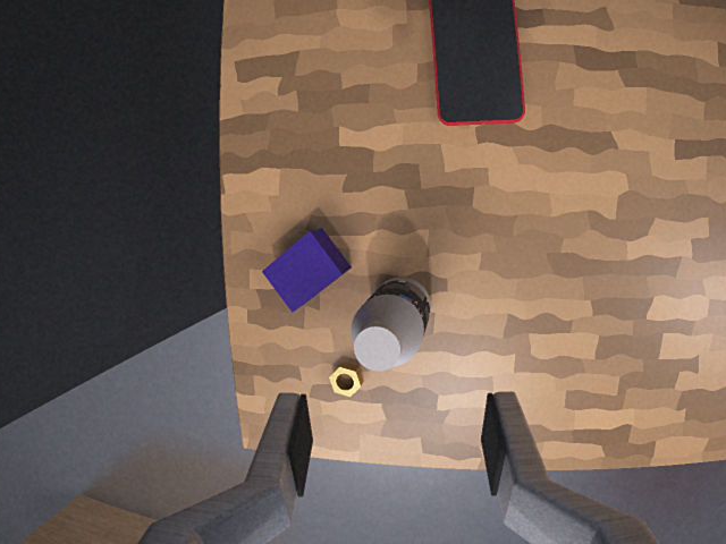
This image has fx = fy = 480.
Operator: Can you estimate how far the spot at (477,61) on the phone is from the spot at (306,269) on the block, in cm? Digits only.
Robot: 21.9
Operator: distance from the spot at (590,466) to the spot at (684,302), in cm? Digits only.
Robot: 17.9
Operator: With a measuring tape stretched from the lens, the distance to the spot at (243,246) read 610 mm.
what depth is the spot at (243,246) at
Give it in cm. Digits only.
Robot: 61
